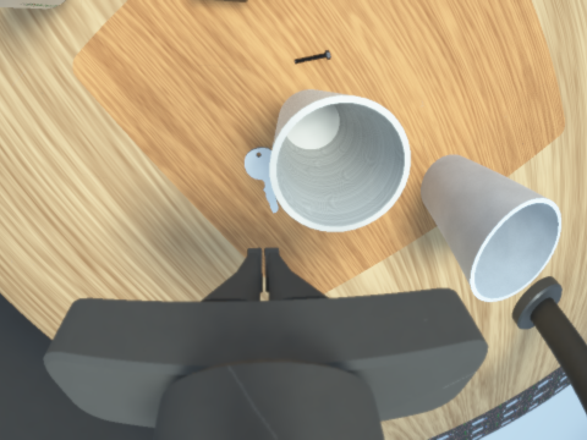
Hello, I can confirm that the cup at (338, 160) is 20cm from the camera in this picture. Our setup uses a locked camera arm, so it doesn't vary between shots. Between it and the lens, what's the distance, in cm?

20 centimetres

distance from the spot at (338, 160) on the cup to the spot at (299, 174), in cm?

About 3.2 centimetres

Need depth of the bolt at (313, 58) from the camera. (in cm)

About 19 centimetres

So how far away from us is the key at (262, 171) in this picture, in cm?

About 22.8 centimetres

